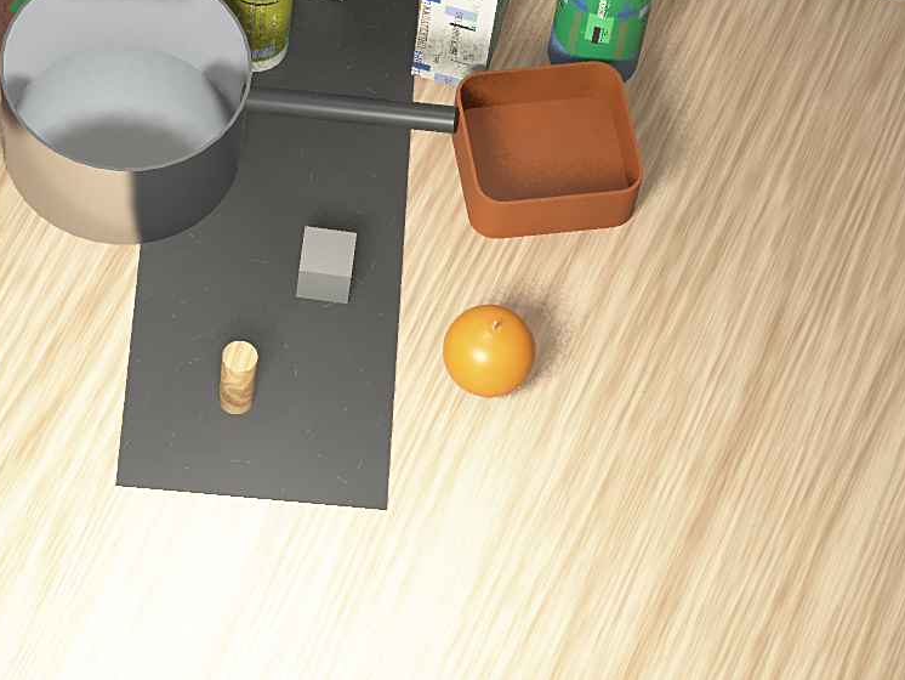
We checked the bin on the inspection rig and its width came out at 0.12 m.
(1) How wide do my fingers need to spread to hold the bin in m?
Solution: 0.12
